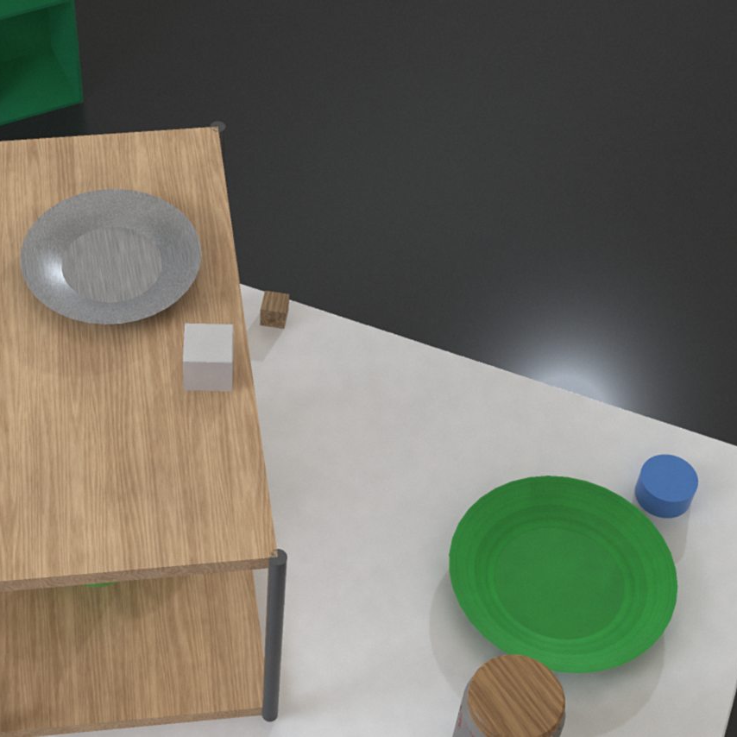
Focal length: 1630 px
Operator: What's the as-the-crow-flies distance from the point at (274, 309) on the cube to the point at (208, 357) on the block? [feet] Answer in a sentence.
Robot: I'd say 1.3 feet.
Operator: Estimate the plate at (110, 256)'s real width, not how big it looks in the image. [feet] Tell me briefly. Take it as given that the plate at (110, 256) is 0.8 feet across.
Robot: 0.8 feet wide.
